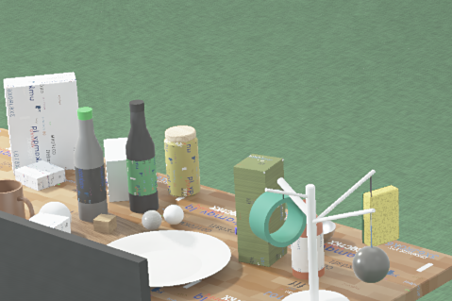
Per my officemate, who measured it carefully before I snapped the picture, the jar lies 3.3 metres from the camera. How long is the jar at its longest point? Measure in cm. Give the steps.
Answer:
Distance = 330.0 cm (your figure)
Edge pixels: (180, 126), (184, 197)
Apparent size = √((184 - 180)² + (197 - 126)²) = 71 px
Focal length ≈ 1910 px
Real size = distance × apparent size / focal length = 330.0 × 71 / 1910 = 12.3 cm
